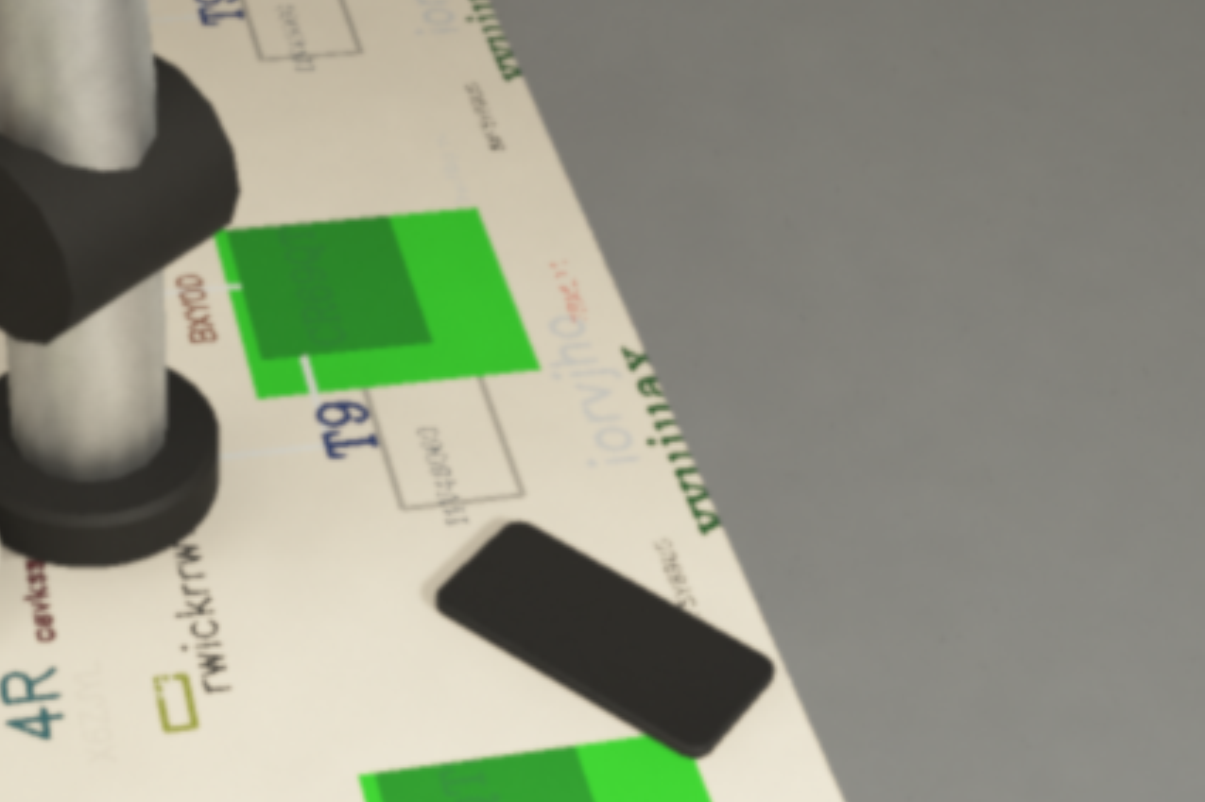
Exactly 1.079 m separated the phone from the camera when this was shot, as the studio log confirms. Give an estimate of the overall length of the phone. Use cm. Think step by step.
Distance from the camera = 107.9 cm (from the question)
Endpoints: (468, 559), (742, 715)
Span in pixels = √((742 - 468)² + (715 - 559)²) = 315 px
Focal length ≈ 2380 px
True span = distance from the camera × span in pixels / focal length = 107.9 × 315 / 2380 = 14.3 cm
